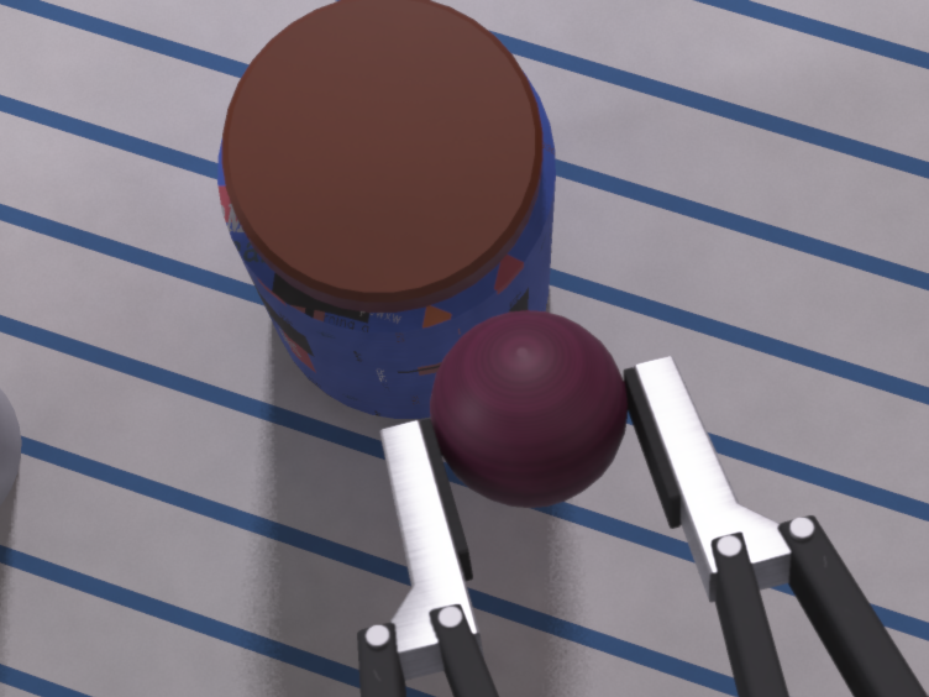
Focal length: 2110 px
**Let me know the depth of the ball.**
43.8 cm

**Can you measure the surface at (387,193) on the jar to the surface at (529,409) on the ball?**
10.9 cm

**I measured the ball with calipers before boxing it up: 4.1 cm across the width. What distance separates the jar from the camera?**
52.7 cm

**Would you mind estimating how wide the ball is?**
4.1 cm

